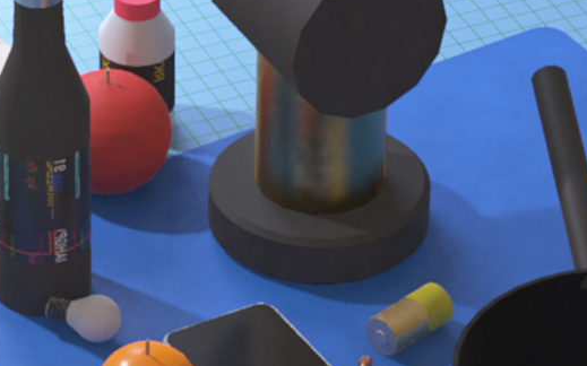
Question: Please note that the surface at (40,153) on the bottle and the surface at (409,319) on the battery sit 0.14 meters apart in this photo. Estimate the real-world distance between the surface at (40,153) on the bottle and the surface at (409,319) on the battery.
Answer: 0.14 meters

